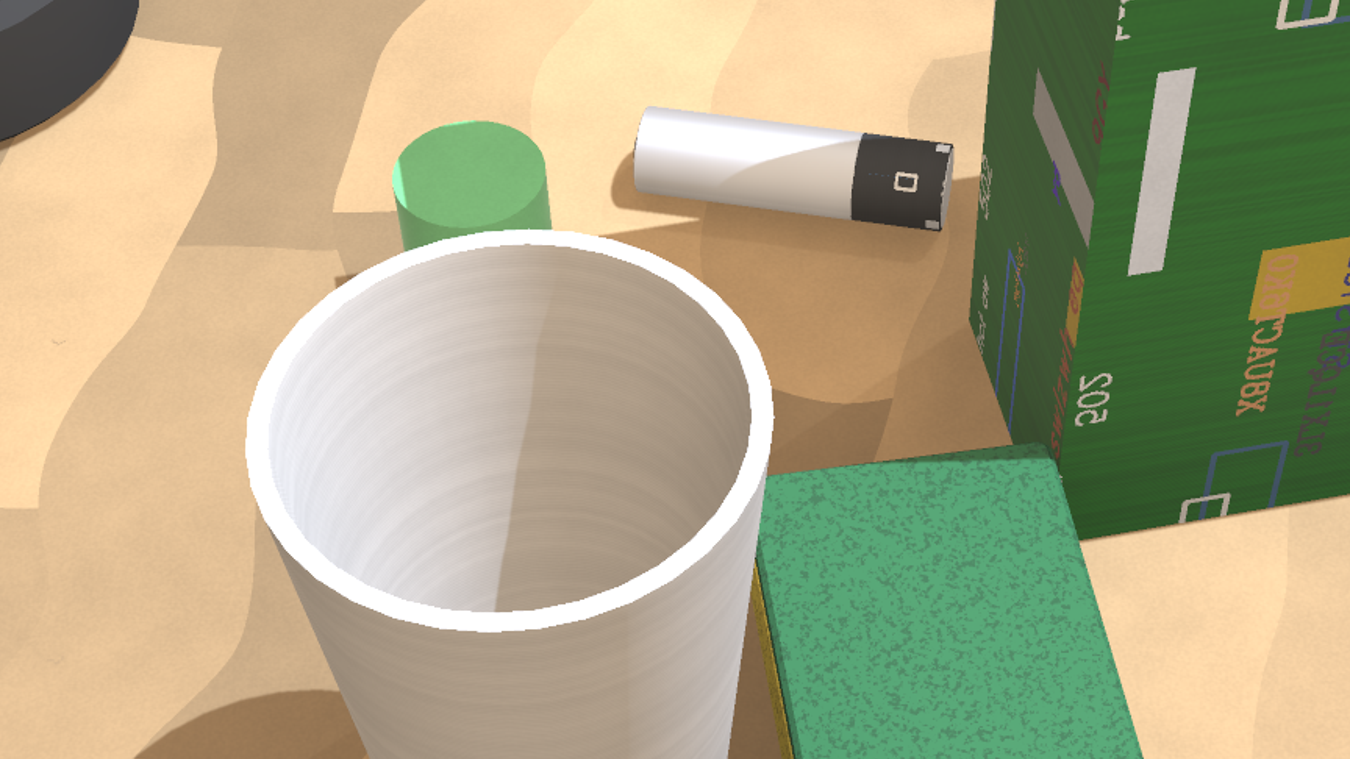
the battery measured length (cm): 6.6
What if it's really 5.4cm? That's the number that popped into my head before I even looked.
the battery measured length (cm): 6.6
